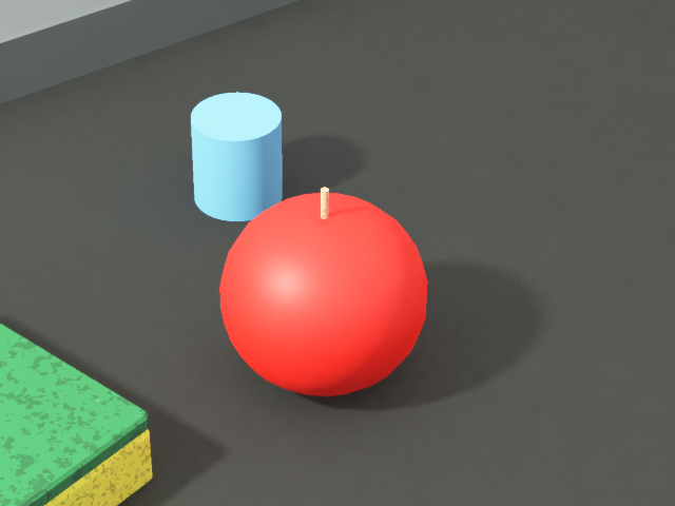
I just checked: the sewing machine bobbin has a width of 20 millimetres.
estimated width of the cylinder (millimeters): 32
